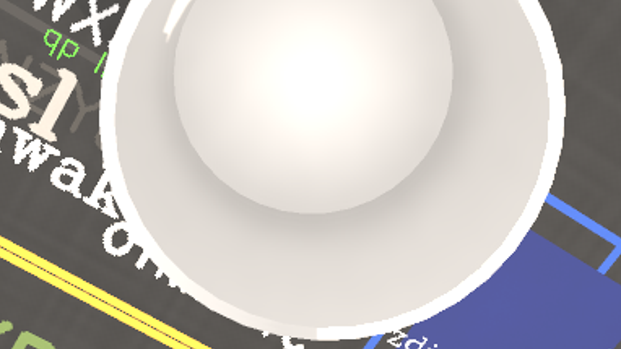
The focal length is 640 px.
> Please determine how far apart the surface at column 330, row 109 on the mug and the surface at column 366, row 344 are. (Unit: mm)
roughly 85 mm
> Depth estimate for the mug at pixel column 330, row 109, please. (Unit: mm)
Roughly 198 mm.
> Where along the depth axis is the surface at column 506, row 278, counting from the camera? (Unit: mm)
221 mm, roughly.
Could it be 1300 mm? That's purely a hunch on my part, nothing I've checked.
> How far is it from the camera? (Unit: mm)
Its depth is about 221 mm.
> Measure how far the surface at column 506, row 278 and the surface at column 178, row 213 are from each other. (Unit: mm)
approx 123 mm
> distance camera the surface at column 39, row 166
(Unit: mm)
It's 202 mm away.
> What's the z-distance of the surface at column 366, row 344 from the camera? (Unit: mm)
It's roughly 226 mm from the lens.
